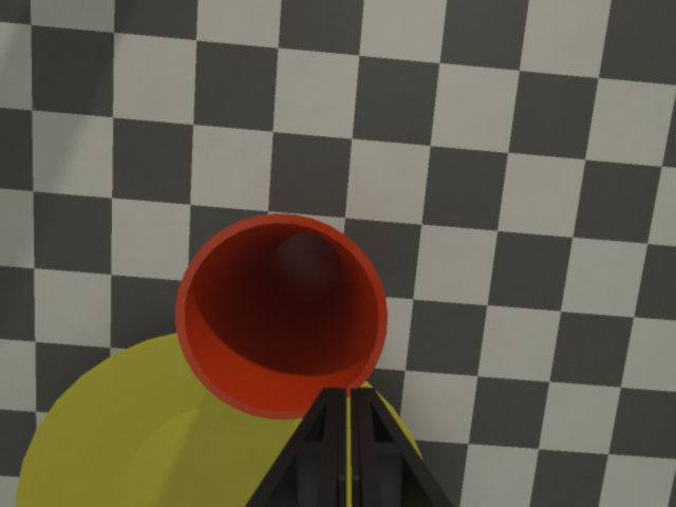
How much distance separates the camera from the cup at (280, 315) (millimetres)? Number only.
202
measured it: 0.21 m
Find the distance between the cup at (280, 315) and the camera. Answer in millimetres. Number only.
210
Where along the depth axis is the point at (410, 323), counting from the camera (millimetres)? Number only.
248
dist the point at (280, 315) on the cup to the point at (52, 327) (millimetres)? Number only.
161
